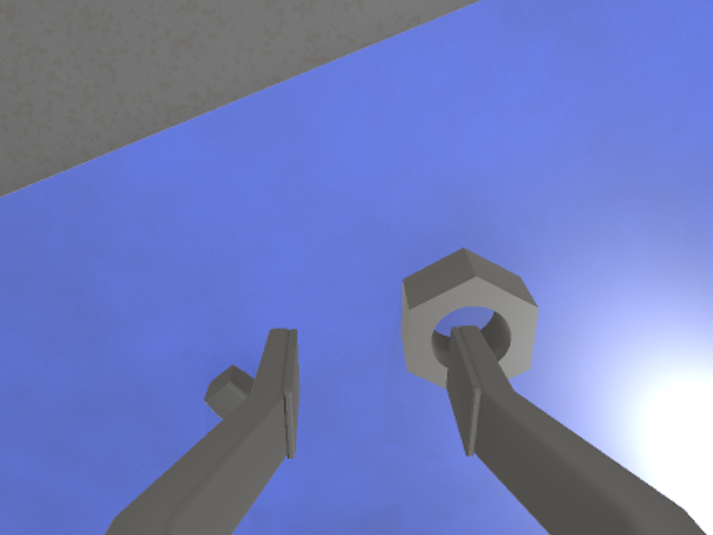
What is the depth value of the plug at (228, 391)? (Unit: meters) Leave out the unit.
0.198
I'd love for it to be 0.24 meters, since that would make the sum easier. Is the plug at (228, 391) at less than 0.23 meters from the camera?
yes
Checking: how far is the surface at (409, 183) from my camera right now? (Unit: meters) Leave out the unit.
0.179
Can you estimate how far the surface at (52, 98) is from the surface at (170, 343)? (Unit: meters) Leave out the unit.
0.088
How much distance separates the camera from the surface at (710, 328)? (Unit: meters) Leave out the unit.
0.205
